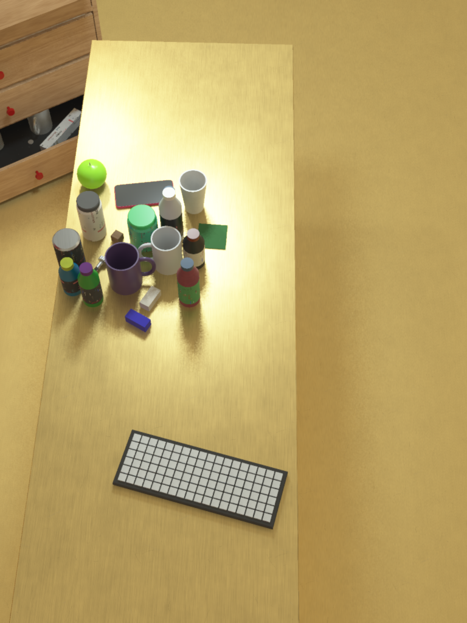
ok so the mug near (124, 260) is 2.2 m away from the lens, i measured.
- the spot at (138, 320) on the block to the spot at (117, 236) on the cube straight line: 0.24 m
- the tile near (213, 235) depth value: 2.28 m
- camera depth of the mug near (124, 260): 2.2 m
